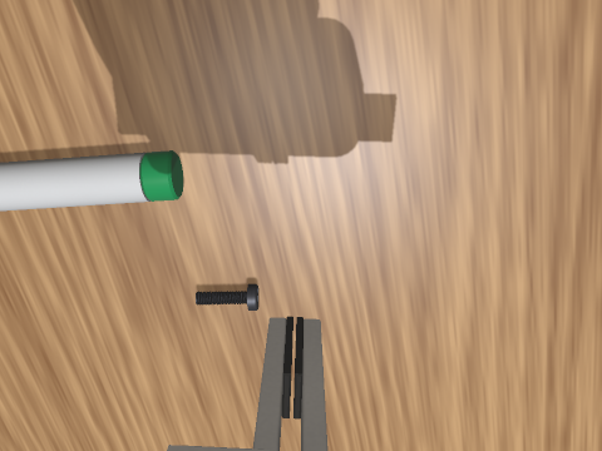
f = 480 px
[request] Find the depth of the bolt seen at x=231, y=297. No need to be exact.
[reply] 20 cm
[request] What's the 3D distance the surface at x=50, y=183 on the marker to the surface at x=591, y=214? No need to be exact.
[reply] 21 cm
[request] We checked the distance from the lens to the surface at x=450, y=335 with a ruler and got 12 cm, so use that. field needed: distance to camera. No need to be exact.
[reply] 12 cm
